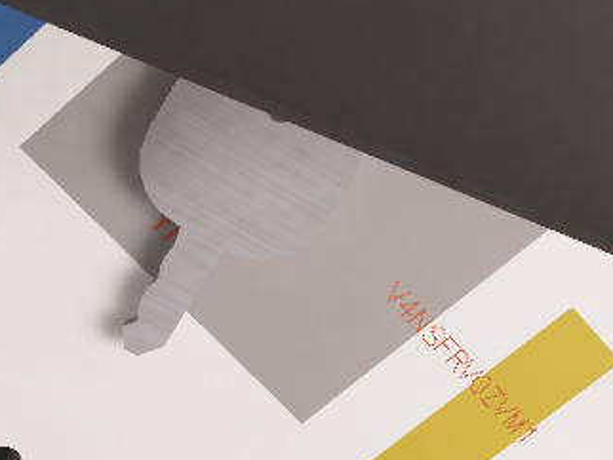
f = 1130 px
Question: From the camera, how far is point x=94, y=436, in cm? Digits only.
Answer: 16.2

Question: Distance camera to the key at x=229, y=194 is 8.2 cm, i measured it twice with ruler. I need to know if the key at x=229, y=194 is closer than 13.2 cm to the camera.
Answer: yes

